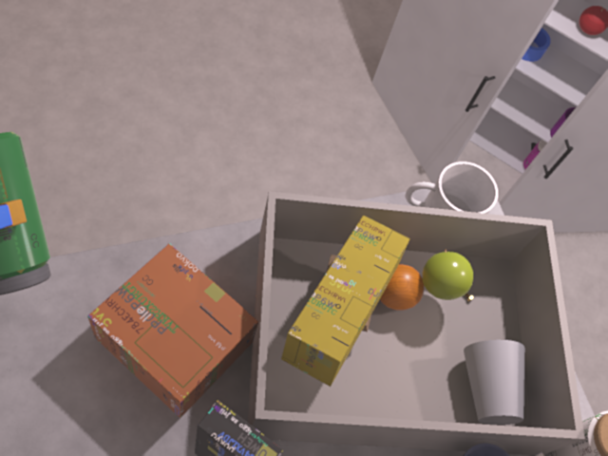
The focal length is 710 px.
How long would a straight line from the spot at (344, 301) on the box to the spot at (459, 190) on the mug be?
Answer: 14 in
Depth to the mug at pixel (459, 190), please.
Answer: 43.9 in
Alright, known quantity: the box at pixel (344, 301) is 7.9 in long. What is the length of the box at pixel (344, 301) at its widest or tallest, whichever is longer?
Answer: 7.9 in
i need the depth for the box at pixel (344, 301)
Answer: 31.1 in
